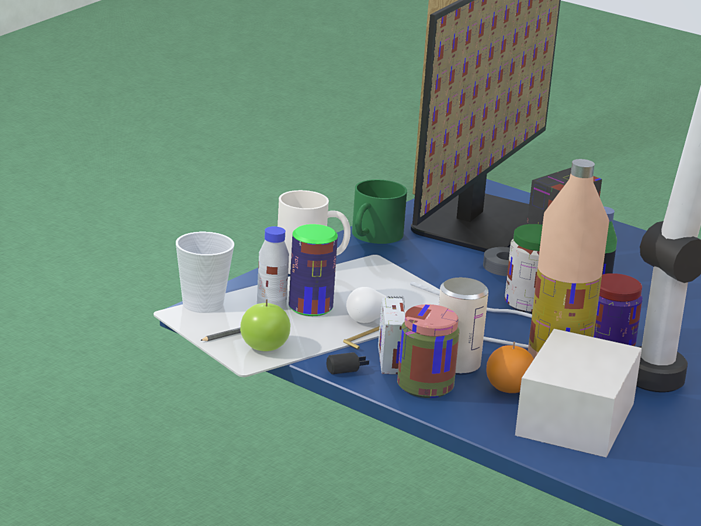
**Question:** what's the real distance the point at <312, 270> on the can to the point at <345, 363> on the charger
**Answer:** ~0.6 ft

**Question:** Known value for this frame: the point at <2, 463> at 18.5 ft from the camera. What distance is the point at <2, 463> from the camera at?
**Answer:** 18.5 ft

